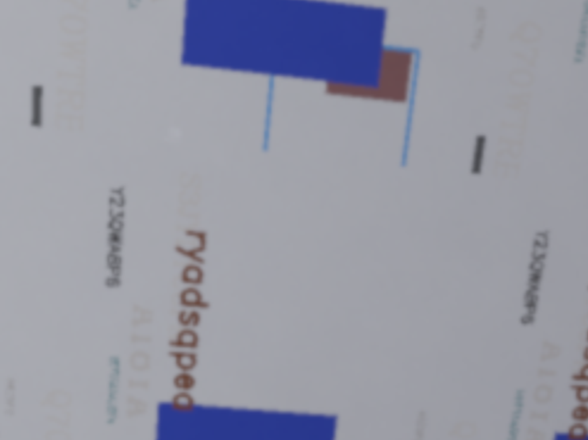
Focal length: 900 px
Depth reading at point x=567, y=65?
18.9 cm.
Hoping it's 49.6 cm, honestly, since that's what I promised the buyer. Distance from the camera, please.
18.9 cm.
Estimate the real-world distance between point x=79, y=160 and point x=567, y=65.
10.7 cm.
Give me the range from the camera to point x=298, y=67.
19 cm.
